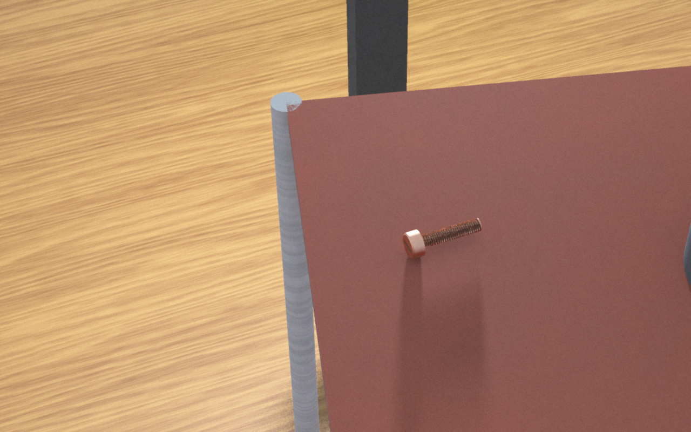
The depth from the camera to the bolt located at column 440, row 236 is 44.5 cm.
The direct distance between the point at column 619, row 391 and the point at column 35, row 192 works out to 225.1 cm.
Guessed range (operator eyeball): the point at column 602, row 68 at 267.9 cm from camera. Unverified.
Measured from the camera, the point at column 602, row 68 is 279.5 cm away.
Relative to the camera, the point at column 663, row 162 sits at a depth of 48 cm.
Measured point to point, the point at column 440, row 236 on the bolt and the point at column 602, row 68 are 243.2 cm apart.
